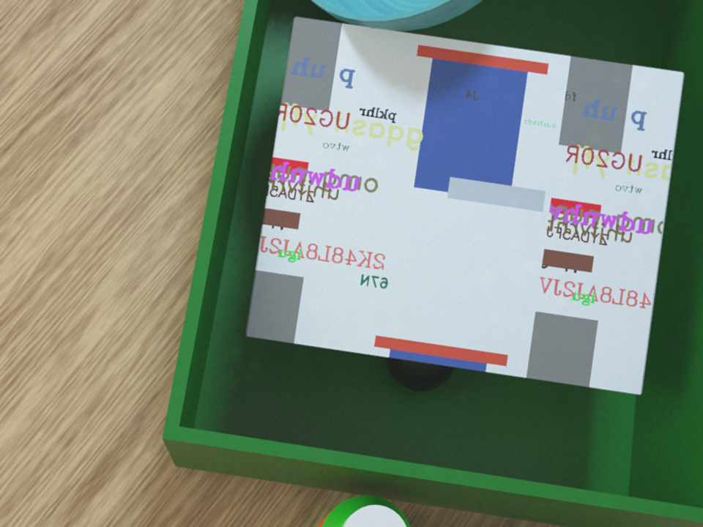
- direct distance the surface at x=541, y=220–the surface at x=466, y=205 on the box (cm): 3.8
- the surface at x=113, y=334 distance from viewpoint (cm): 67
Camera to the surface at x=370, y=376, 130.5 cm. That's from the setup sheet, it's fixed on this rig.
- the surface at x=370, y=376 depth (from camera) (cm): 130.5
